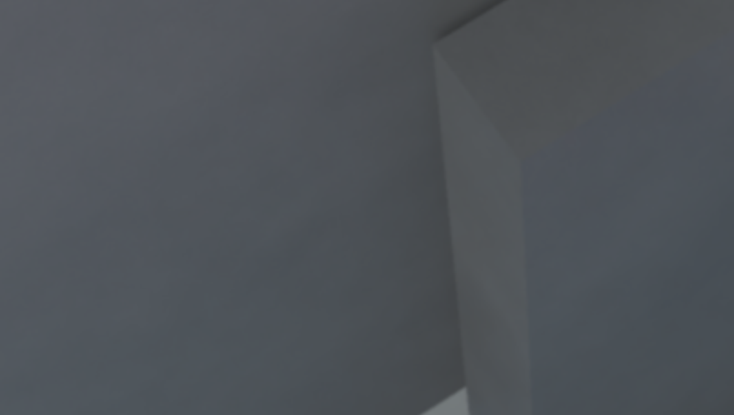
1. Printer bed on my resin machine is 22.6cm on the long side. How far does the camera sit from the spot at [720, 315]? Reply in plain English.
The depth of the spot at [720, 315] is 61.2cm.
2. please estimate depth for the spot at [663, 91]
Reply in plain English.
The spot at [663, 91] sits 50.2cm from the camera.
